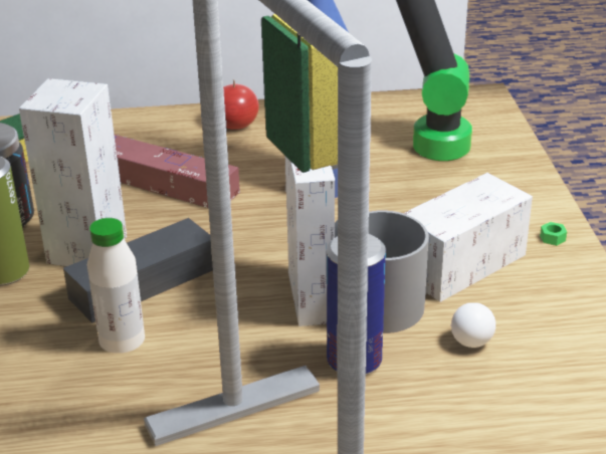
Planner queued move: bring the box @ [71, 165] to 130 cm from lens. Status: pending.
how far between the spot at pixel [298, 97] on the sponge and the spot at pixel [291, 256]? Approx. 46 cm
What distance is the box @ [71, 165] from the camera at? Approx. 111.5 cm
